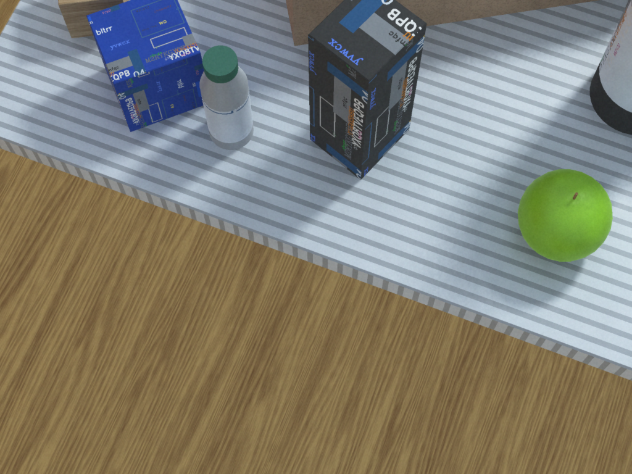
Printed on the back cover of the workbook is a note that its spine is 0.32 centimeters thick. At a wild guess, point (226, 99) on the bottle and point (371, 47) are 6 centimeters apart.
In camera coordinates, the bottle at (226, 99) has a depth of 96 centimeters.
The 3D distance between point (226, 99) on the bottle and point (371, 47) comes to 15.4 centimeters.
